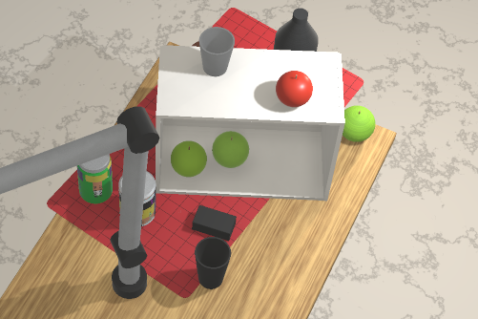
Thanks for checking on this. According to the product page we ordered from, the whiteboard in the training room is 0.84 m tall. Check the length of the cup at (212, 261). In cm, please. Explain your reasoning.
Distance ≈ 235.5 cm
Edges: (212, 237), (212, 288)
Size in pixels = 288 - 237 = 51 px
Focal length ≈ 1210 px
Physical size = distance × size in pixels / focal length = 235.5 × 51 / 1210 = 9.9 cm
